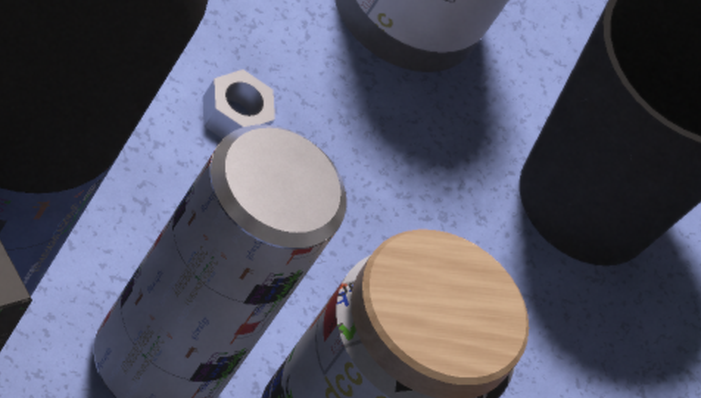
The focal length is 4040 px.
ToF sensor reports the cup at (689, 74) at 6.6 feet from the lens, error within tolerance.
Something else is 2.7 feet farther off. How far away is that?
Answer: 9.3 feet
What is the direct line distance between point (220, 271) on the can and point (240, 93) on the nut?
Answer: About 0.8 feet
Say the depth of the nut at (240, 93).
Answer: About 6.5 feet
